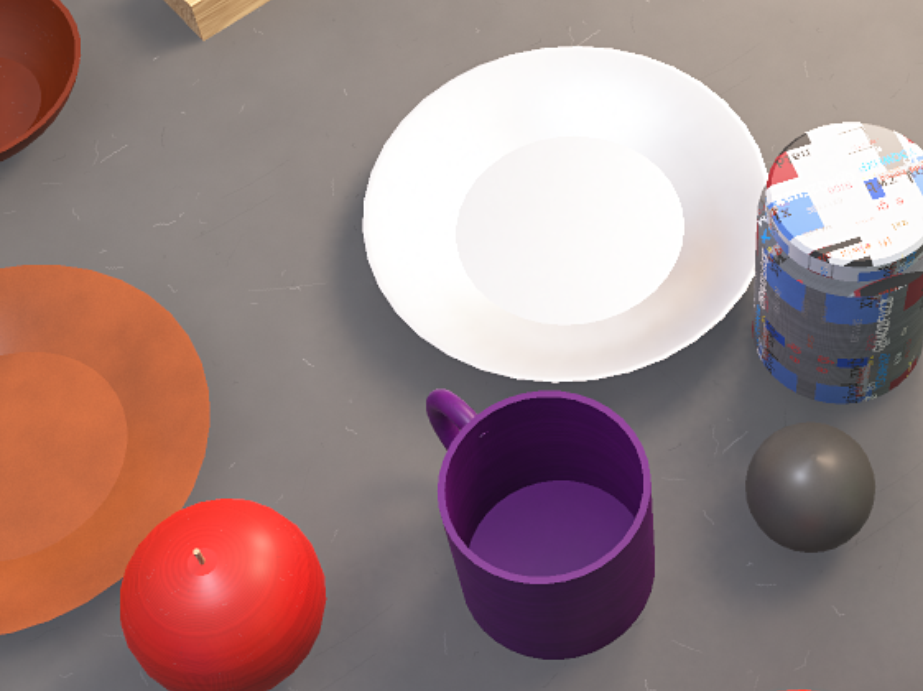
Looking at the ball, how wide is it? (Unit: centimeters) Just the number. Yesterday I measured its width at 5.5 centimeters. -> 5.5
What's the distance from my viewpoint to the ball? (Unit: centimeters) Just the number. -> 75.3
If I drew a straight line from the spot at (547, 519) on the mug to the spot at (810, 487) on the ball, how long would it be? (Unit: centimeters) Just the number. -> 12.6
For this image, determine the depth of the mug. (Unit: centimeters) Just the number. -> 80.3
